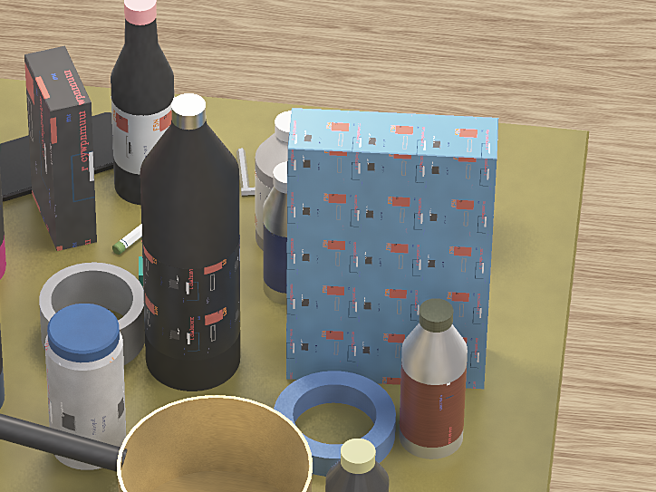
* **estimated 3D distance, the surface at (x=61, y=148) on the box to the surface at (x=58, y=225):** 0.1 m
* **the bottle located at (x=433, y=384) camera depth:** 3.42 m
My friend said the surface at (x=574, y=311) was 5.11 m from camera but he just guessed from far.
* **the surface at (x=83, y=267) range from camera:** 3.6 m
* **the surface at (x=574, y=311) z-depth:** 4.77 m
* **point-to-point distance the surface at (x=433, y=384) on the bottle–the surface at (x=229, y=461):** 0.2 m
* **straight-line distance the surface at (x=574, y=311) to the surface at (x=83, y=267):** 1.29 m
